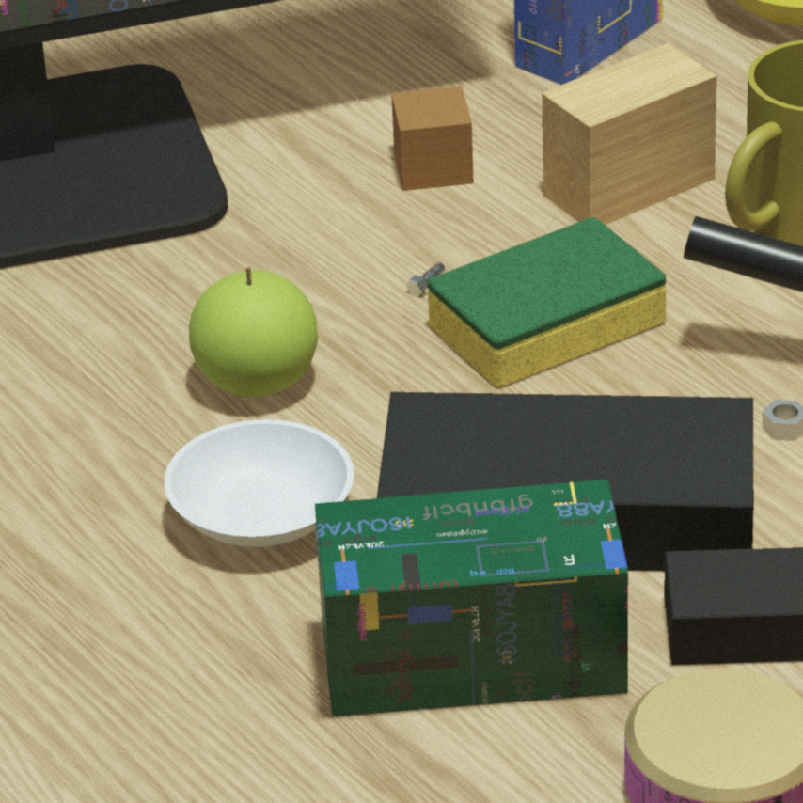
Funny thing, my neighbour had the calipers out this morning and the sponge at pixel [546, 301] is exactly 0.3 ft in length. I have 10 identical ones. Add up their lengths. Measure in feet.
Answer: 3 ft
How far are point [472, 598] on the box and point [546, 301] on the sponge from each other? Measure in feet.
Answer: 0.7 ft
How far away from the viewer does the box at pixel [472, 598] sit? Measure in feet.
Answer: 4.2 ft
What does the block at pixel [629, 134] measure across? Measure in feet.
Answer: 0.3 ft
